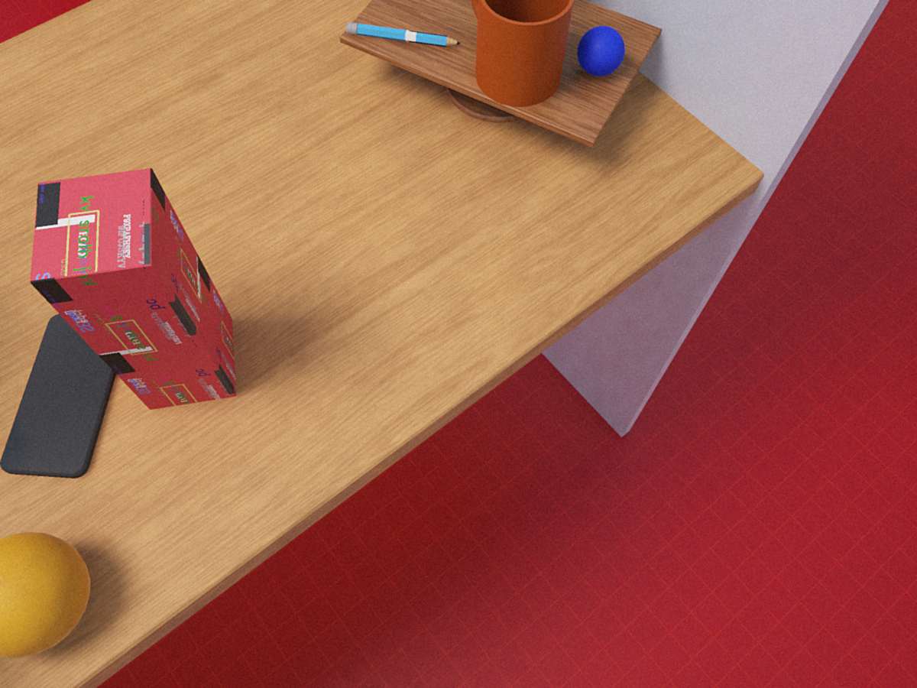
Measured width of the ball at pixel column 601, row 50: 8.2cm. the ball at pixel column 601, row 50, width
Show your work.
True span: about 8.2 cm, as given
So the width is 8.2 cm.
